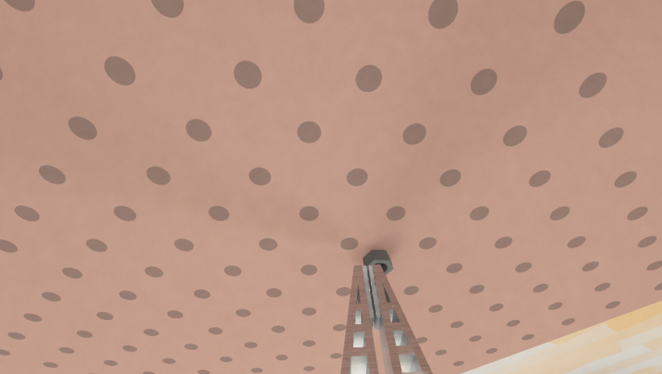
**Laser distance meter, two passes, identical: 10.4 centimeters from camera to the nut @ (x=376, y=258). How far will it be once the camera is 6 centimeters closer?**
4.4 centimeters

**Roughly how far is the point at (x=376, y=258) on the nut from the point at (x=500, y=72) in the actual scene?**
around 6.8 centimeters

